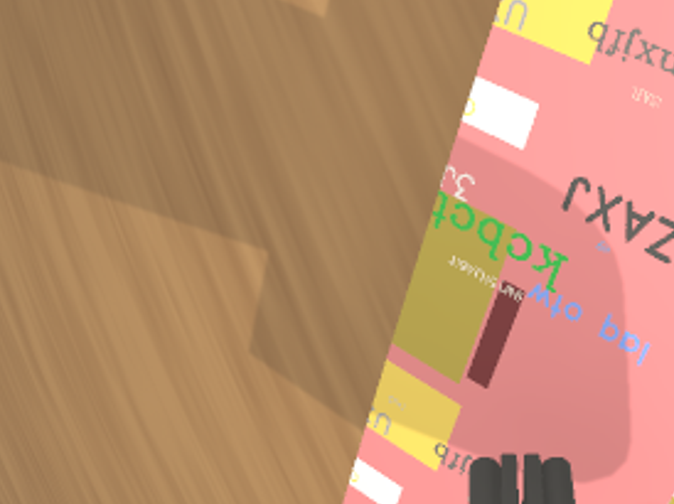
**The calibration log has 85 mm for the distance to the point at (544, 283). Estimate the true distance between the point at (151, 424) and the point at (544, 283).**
127 mm

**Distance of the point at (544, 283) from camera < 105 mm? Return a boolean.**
True

